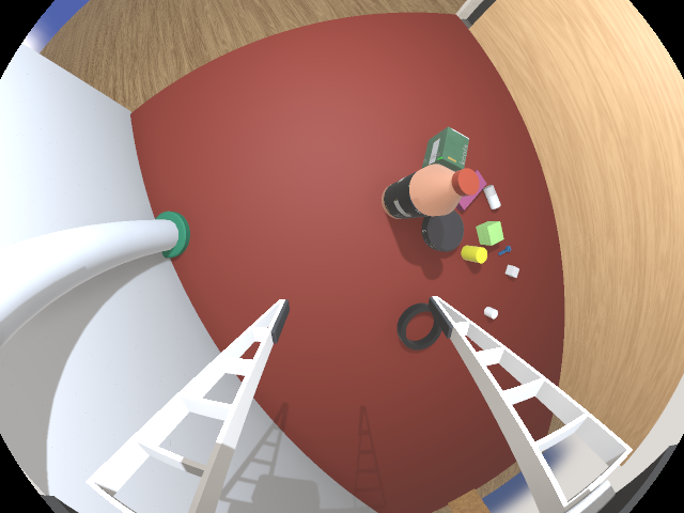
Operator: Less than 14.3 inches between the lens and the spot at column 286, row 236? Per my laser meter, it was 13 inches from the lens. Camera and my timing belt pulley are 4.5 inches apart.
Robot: Yes
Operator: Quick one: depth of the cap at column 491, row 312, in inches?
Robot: Approximately 14.6 inches
